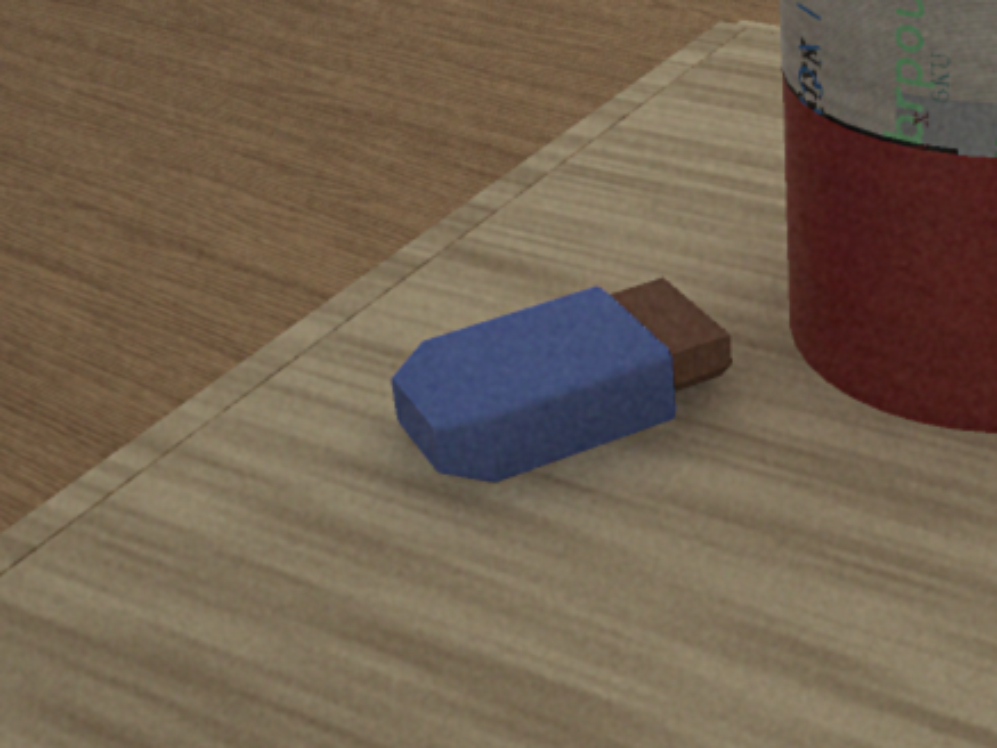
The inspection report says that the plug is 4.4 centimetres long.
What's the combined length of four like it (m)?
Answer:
0.176 metres
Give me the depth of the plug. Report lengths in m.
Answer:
0.239 metres
